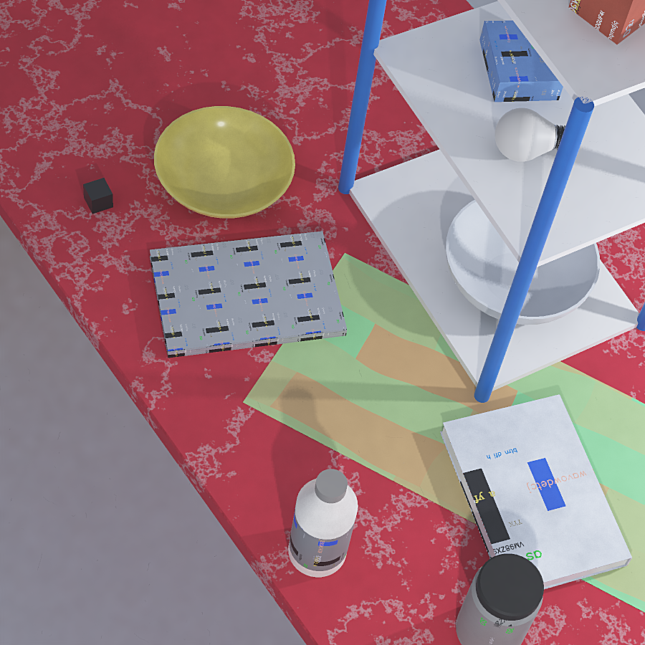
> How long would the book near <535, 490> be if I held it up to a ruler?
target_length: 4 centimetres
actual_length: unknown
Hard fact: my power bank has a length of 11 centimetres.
20 centimetres
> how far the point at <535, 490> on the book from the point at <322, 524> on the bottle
27 centimetres
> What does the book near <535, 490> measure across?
14 centimetres
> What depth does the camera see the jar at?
150 centimetres
